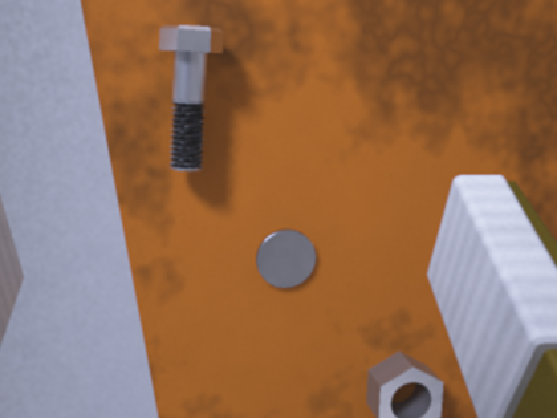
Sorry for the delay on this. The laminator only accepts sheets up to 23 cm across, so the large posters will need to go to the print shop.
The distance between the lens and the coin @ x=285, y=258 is 24.1 cm.
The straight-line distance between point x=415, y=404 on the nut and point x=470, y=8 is 15.7 cm.
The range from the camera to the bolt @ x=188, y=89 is 20.5 cm.
